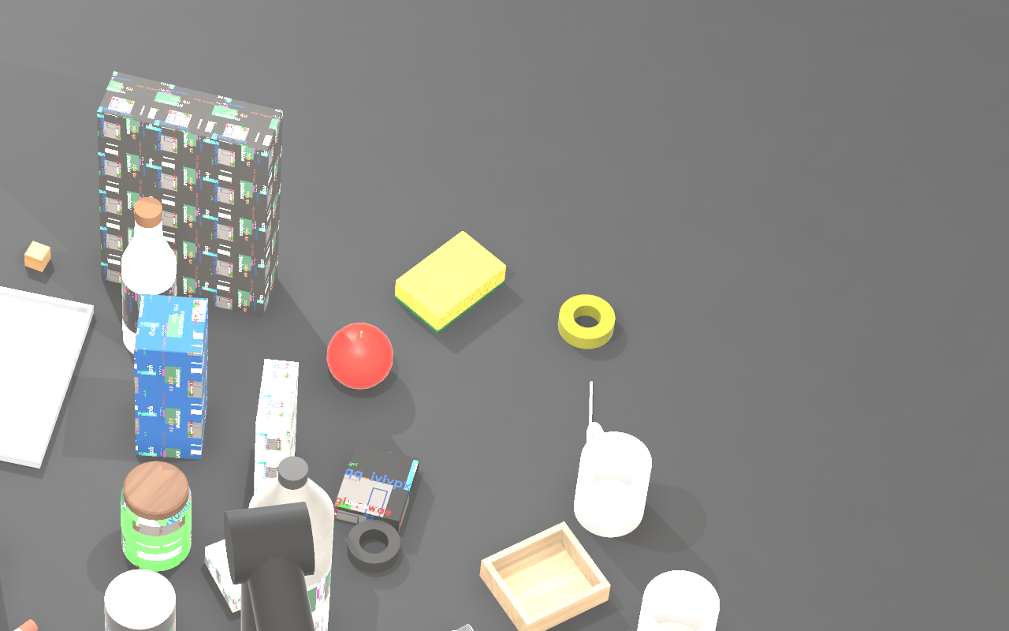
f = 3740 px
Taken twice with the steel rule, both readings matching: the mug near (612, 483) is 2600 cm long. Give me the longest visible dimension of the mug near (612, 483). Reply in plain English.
That 2600 cm doesn't fit this picture. I'd estimate 12 cm.

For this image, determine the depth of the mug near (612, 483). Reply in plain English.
About 415 cm.

